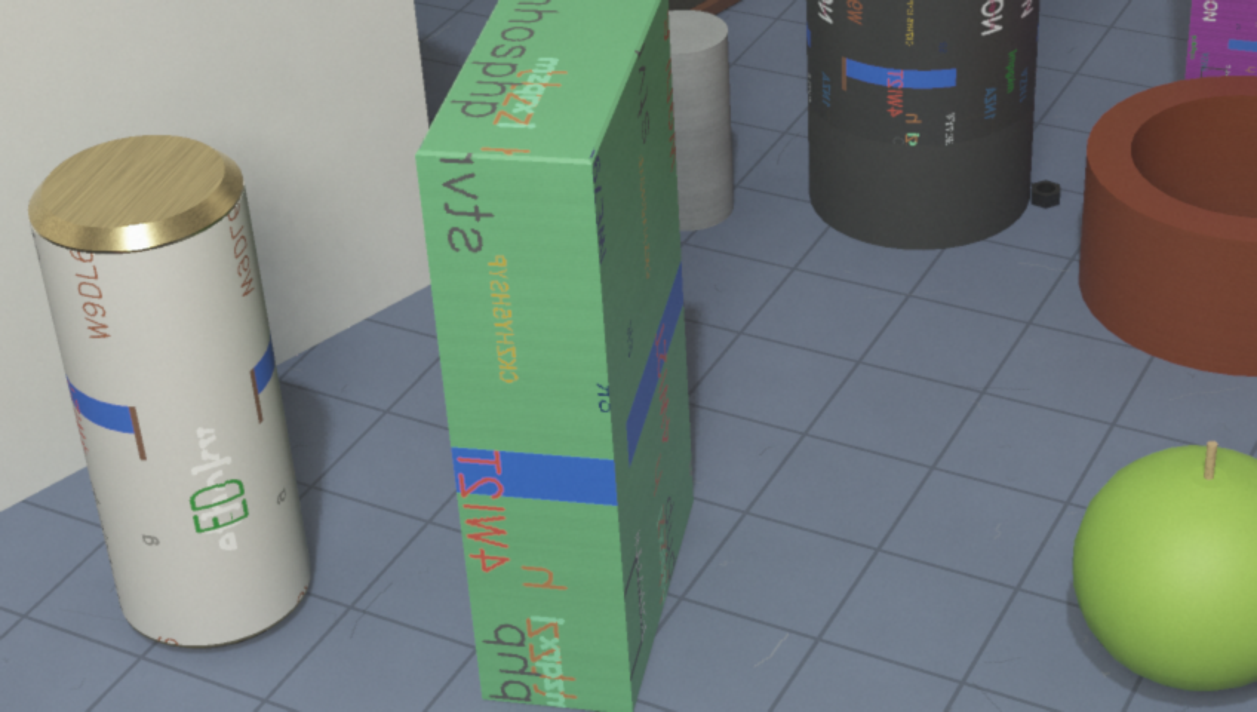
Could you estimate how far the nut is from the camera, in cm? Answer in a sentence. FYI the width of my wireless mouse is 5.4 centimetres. Along the camera's viewing axis, the nut is 79.3 centimetres out.
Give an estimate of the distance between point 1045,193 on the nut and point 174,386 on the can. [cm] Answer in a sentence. A string stretched from point 1045,193 on the nut to point 174,386 on the can would measure 33.8 centimetres.
